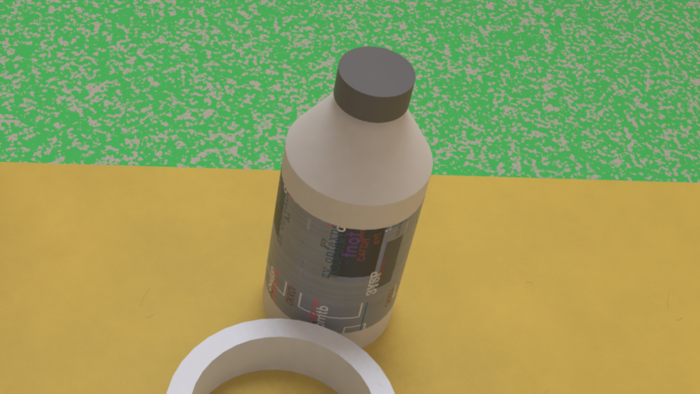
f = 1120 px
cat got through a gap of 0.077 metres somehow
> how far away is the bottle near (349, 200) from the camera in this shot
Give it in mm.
It's 434 mm away.
